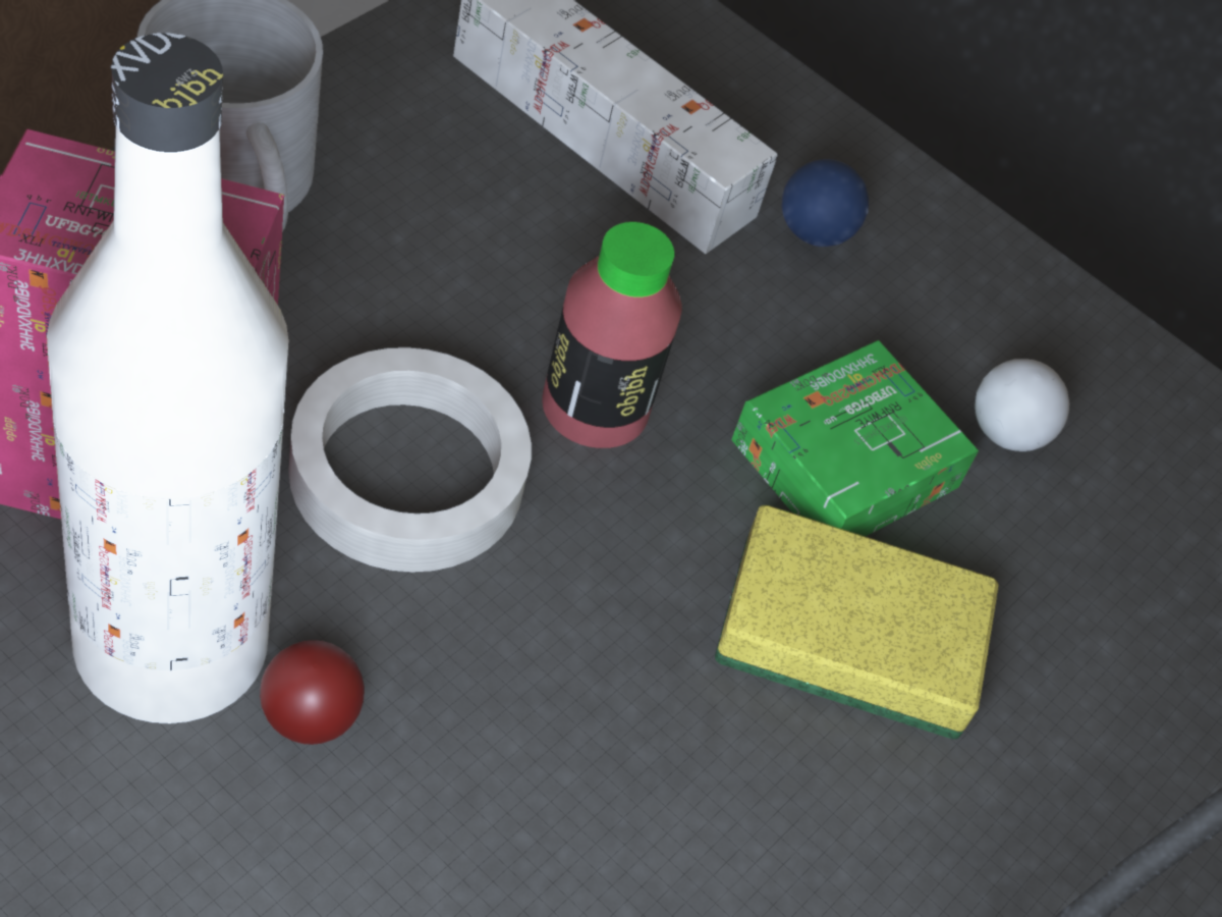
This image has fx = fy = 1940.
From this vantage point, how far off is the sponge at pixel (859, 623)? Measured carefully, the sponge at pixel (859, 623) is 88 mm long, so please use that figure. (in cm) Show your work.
Real span ≈ 8.8 cm, as given
Endpoints: (734, 582), (985, 662)
Span in the image = √((985 - 734)² + (662 - 582)²) = 263 px
Distance = focal length · real span / span in the image = 1940 · 8.8 / 263 = 64.9 cm
